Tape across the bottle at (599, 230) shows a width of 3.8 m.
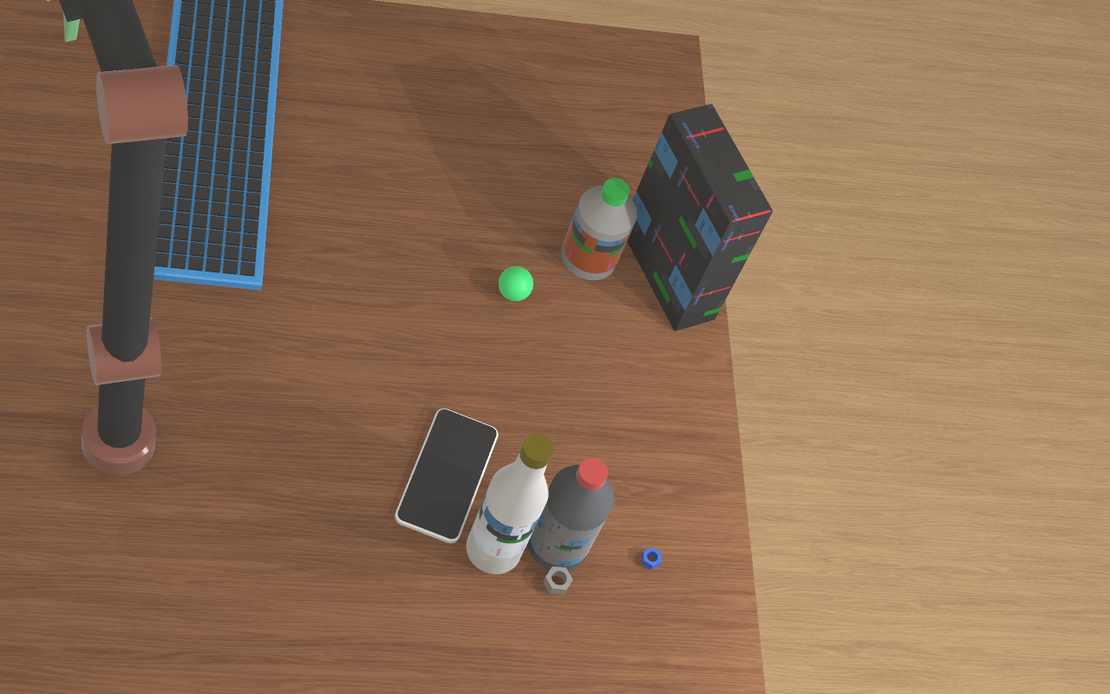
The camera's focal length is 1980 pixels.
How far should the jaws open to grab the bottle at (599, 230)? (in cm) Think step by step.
3.8 m can't be right, so I'll go by the picture.
Distance ≈ 224.7 cm
Opposite edges: (573, 217), (627, 239)
Apparent span = √((627 − 573)² + (239 − 217)²) = 58 px
Actual span = distance × apparent span / focal length = 224.7 × 58 / 1980 = 6.6 cm
